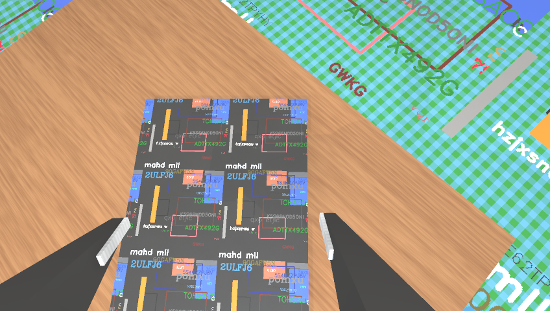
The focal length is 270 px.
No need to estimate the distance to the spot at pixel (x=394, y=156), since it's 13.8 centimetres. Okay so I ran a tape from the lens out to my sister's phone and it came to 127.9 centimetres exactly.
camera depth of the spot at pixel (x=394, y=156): 13.8 centimetres
